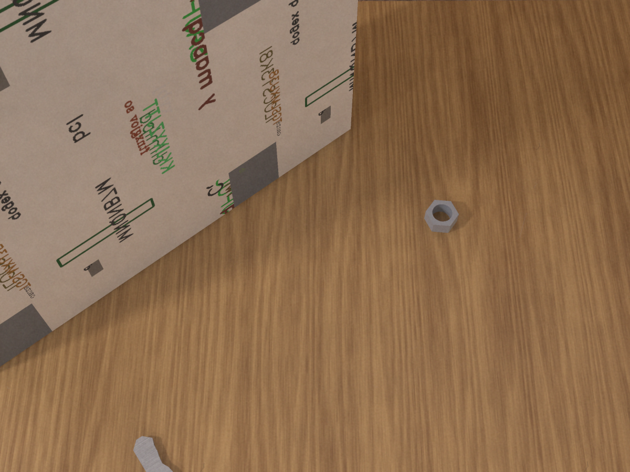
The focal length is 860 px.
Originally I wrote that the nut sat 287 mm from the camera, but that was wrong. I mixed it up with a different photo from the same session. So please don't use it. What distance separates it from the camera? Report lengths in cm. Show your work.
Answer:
True size ≈ 1.4 cm
Edge pixels: (425, 214), (457, 217)
Size in the image = √((457 - 425)² + (217 - 214)²) = 32 px
Depth = focal length × true size / size in the image = 860 × 1.4 / 32 = 37.6 cm
